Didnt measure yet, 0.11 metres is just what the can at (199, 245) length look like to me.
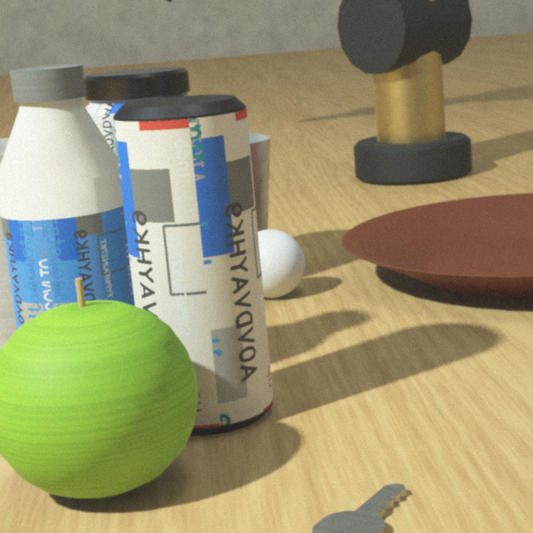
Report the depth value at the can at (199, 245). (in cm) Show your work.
True span ≈ 13.7 cm
Edge pixels: (178, 96), (209, 434)
Apparent span = √((209 - 178)² + (434 - 96)²) = 339 px
Focal length ≈ 1160 px
Depth = focal length · true span / apparent span = 1160 · 13.7 / 339 = 46.9 cm
